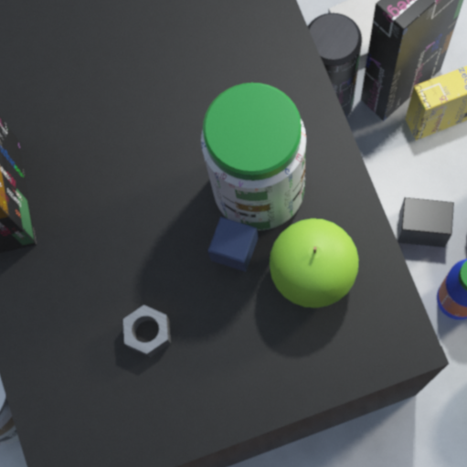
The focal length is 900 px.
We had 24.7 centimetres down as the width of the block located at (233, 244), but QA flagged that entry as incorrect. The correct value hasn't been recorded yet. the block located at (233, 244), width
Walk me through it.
Distance from the camera ~ 67.6 cm
Opposite edges: (213, 237), (252, 250)
Size in the image = sqrt((252 - 213)**2 + (250 - 237)**2) = 41 px
True size = distance from the camera * size in the image / focal length = 67.6 * 41 / 900 = 3.1 cm
